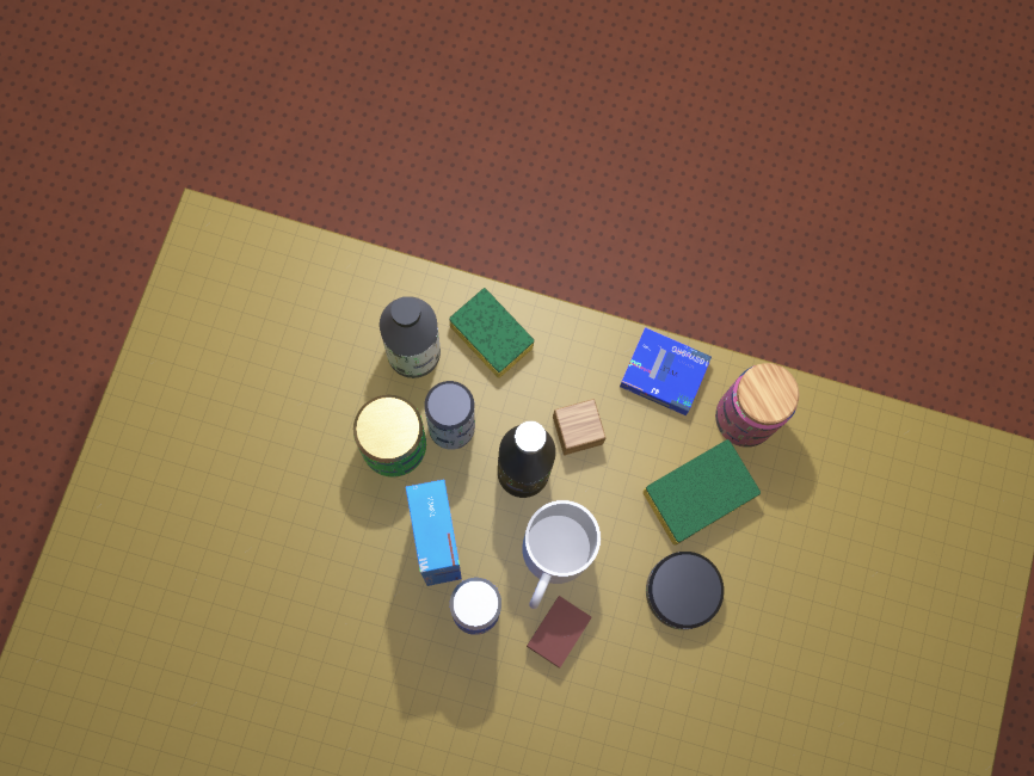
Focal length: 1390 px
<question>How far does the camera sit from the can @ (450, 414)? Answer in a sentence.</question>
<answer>Along the camera's viewing axis, the can @ (450, 414) is 147 cm out.</answer>
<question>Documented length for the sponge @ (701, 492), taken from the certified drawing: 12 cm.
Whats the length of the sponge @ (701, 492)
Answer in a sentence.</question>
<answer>The overall length of the sponge @ (701, 492) works out to 12 cm.</answer>
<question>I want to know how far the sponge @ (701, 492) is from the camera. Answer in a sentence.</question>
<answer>Relative to the camera, the sponge @ (701, 492) sits at a depth of 162 cm.</answer>
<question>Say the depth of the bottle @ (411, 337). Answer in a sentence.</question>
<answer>Along the camera's viewing axis, the bottle @ (411, 337) is 151 cm out.</answer>
